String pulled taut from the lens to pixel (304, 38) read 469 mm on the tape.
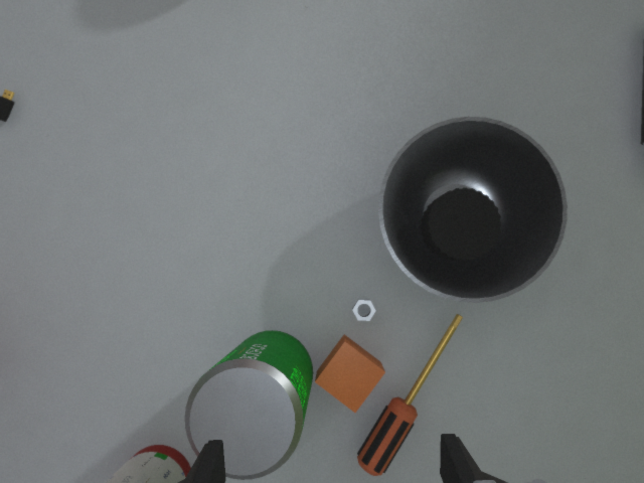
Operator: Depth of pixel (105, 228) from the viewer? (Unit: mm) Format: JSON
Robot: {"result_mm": 466}
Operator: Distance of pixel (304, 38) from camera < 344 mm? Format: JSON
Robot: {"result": false}
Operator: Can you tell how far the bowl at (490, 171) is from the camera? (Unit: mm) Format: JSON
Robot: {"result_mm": 443}
